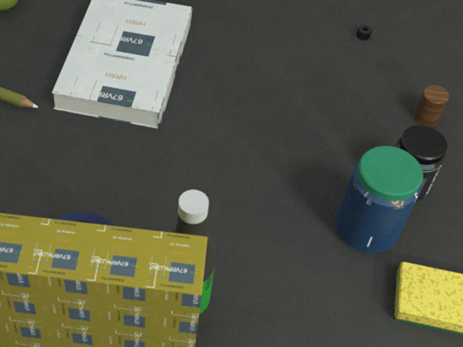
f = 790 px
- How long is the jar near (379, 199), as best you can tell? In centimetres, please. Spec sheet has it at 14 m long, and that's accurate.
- I think there's been a mix-up: it looks like 14.3 centimeters, not 14 m.
